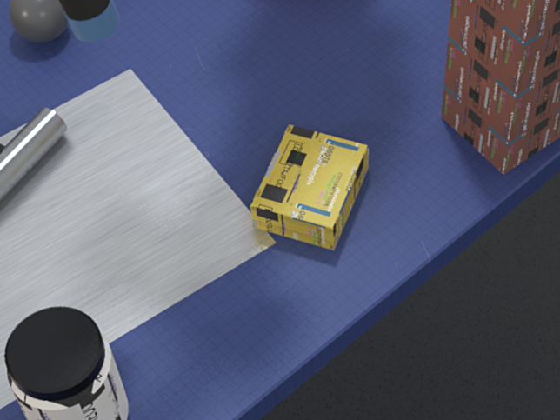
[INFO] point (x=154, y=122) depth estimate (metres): 1.004
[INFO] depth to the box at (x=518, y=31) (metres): 0.832
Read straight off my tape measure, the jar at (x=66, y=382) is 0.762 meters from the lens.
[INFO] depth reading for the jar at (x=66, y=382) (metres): 0.762
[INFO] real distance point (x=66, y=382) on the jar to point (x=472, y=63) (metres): 0.375
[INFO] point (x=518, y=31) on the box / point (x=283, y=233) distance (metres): 0.233
